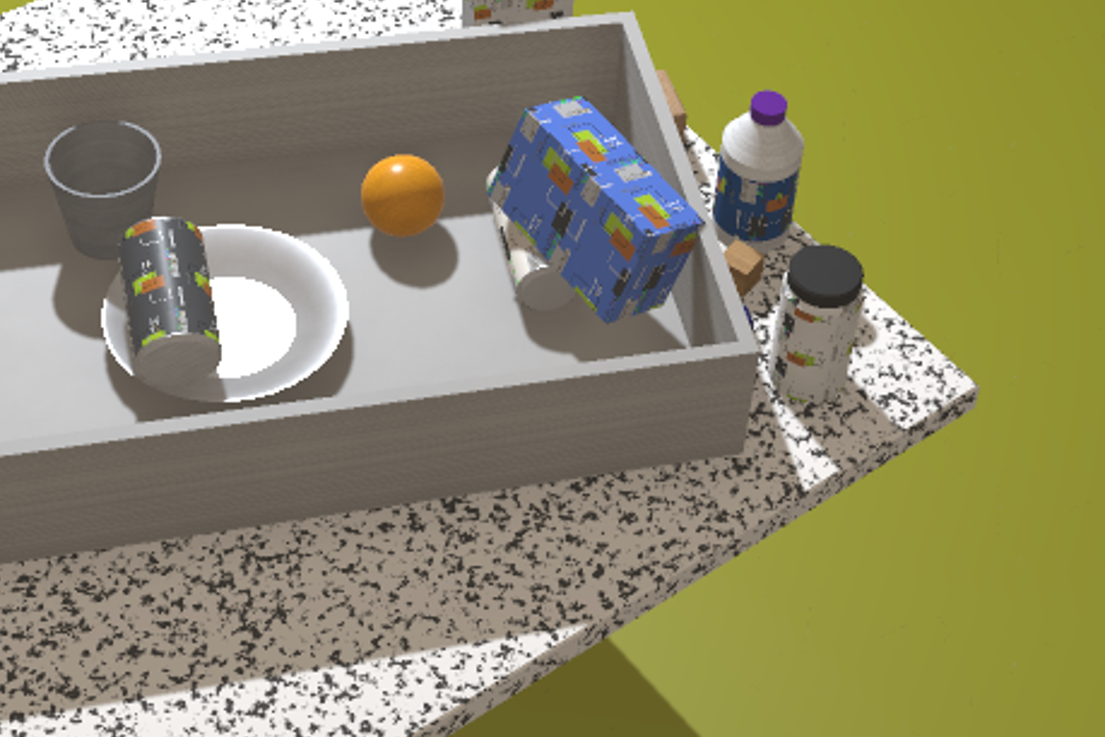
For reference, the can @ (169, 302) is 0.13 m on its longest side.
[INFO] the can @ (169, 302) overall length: 0.13 m
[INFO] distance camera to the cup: 2 m
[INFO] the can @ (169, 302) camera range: 1.84 m
